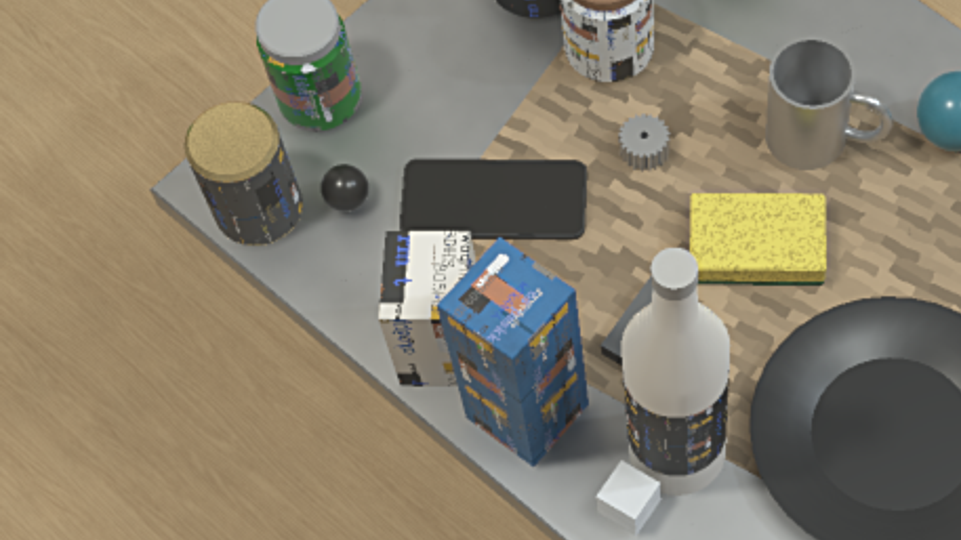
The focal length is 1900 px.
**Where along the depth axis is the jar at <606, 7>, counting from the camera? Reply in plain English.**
1.54 m.

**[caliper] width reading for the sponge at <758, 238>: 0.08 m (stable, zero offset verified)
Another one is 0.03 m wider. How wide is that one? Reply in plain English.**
That would be 0.11 m.

